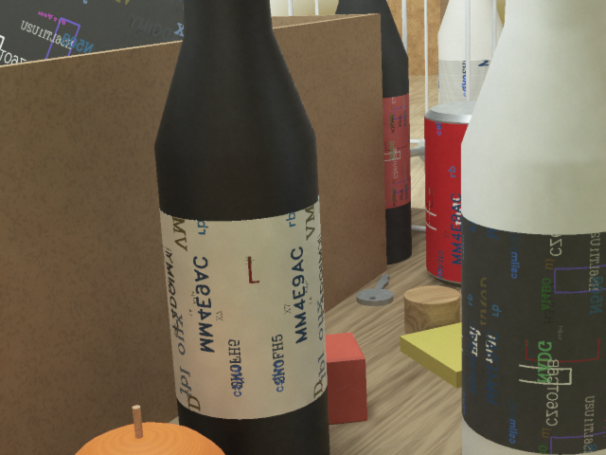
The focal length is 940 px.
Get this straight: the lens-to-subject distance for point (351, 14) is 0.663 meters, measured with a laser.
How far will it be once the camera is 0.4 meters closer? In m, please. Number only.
0.263
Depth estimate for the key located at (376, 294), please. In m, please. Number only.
0.643
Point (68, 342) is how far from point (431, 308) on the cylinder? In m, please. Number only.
0.235
